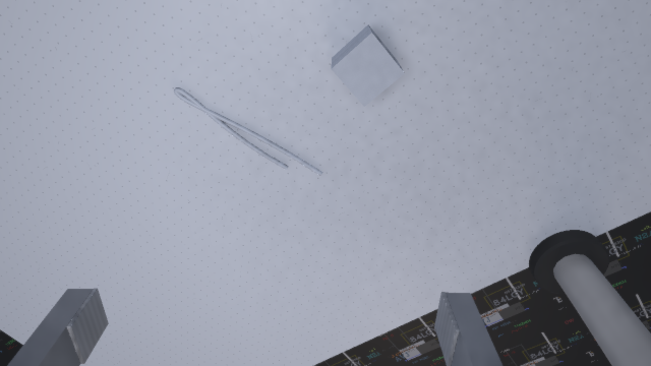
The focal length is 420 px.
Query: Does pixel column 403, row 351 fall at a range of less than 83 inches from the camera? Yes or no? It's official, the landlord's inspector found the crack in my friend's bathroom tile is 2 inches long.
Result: Yes
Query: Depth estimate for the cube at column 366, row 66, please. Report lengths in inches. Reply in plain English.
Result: Around 15 inches.
